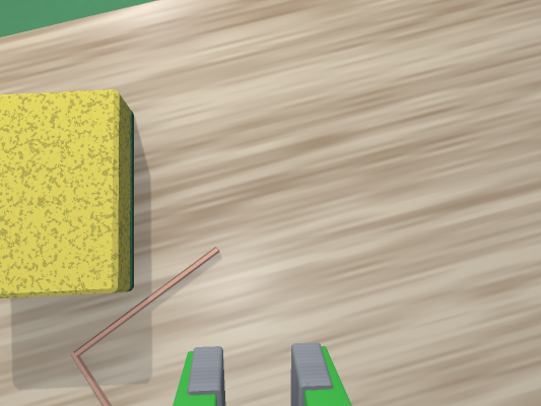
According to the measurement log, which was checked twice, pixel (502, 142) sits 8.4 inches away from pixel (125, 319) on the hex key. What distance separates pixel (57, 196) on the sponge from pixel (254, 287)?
It comes to 4 inches.
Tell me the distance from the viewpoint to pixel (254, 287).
The camera is 8.4 inches from pixel (254, 287).
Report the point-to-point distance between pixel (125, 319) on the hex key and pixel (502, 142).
The stated value is 8.4 inches.
